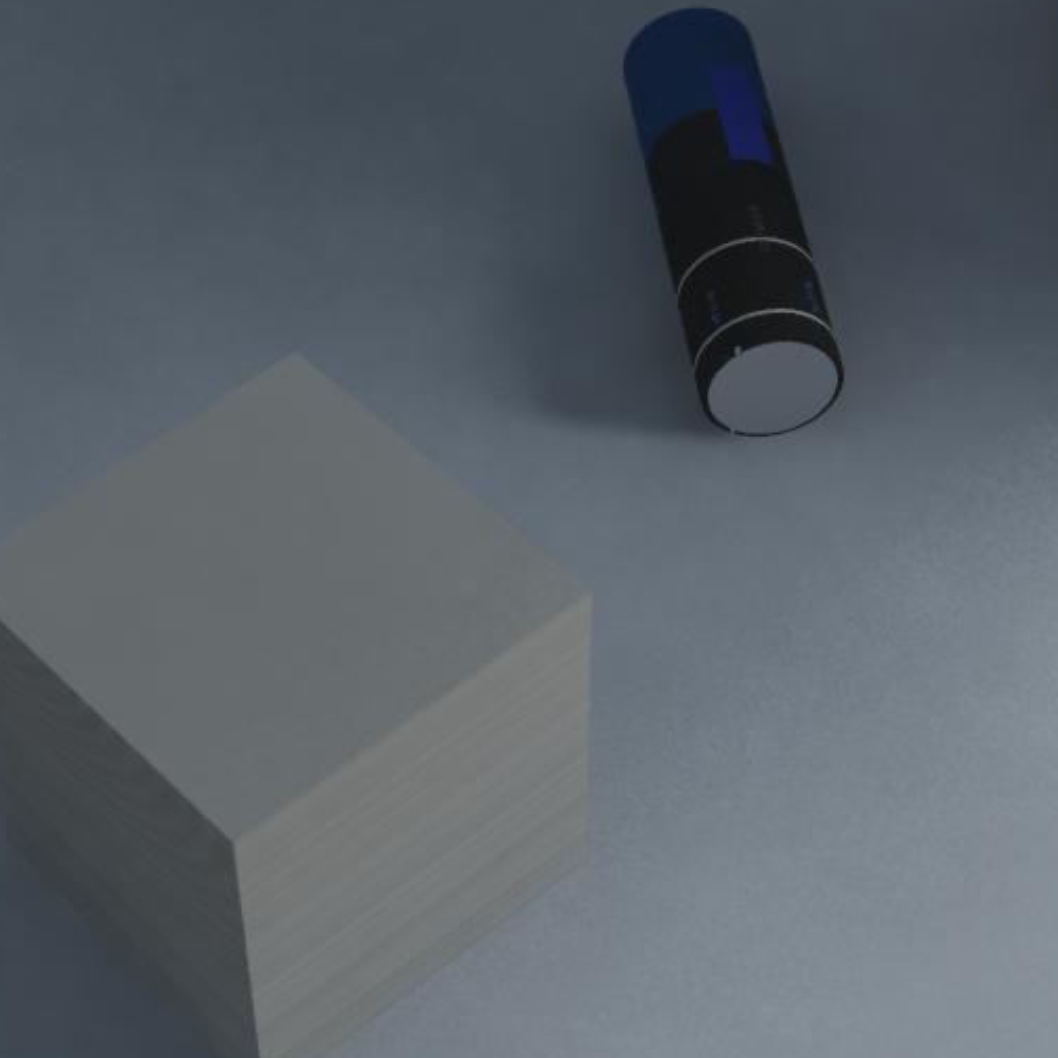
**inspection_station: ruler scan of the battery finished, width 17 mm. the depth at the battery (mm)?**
That's 393 mm.

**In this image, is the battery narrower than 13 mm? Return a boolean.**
False

